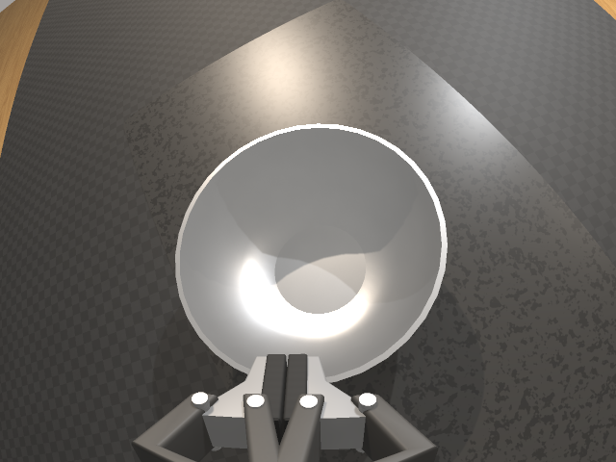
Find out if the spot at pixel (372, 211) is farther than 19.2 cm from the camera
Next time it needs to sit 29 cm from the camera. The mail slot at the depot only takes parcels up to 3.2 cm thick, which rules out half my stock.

yes

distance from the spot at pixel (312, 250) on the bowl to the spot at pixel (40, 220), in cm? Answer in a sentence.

The 3D distance between the spot at pixel (312, 250) on the bowl and the spot at pixel (40, 220) comes to 29.4 cm.

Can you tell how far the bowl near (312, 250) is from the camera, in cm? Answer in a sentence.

Along the camera's viewing axis, the bowl near (312, 250) is 26.1 cm out.

